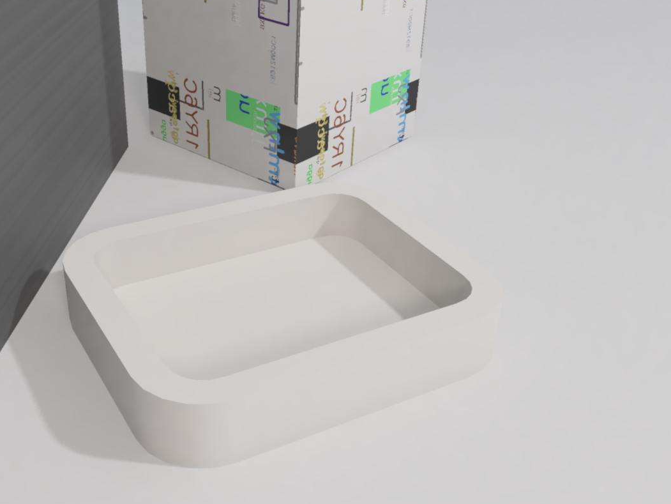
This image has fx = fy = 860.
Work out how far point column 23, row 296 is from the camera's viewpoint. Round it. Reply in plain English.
I'd estimate 8 inches.
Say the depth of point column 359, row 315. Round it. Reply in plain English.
It's 9 inches away.
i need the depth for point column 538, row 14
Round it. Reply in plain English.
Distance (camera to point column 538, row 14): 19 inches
The camera is 19 inches from point column 538, row 14.
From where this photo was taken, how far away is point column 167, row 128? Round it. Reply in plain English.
12 inches.
